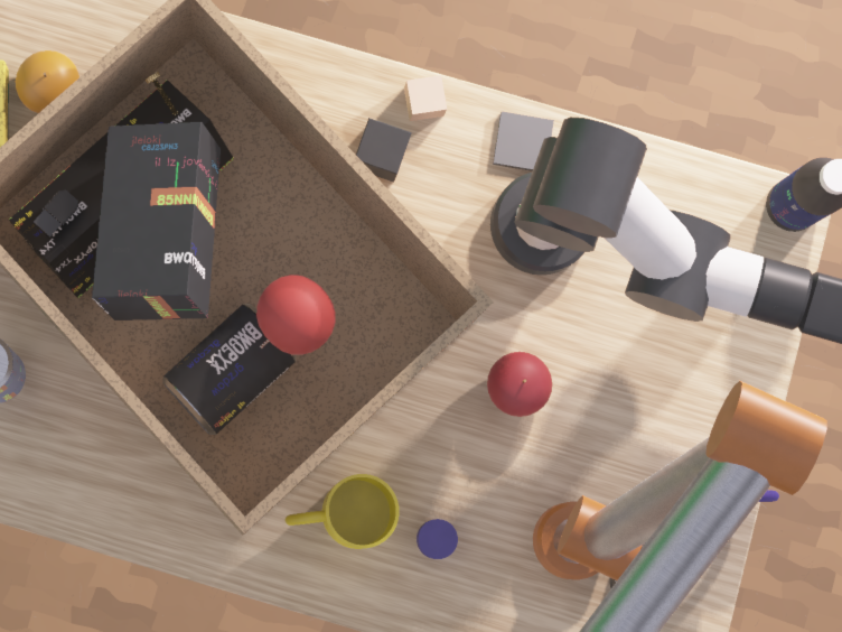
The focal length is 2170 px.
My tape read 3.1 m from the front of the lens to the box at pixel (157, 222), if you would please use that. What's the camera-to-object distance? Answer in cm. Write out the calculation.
Depth = 310.0 cm (given)
There's nothing to calculate: the depth is 310.0 cm.
